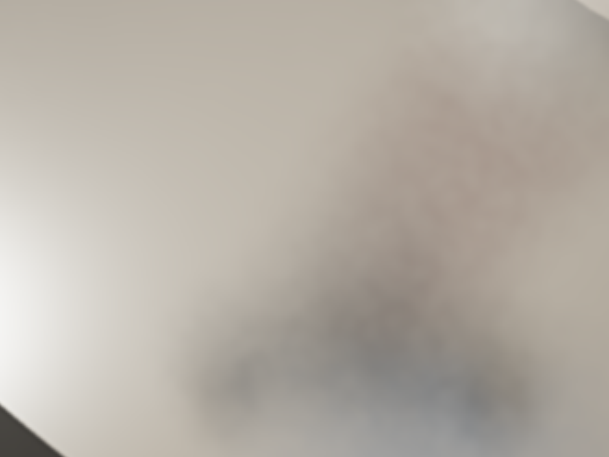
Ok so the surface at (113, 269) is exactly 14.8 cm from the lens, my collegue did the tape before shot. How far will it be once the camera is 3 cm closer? 11.8 cm
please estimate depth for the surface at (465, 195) 13.7 cm
